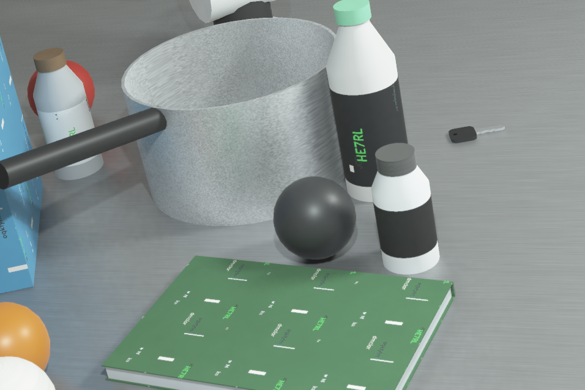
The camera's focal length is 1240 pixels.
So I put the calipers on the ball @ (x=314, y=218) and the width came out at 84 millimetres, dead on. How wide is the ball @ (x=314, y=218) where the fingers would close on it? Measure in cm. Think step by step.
Actual size = 8.4 cm (your figure)
Answer: 8.4 cm
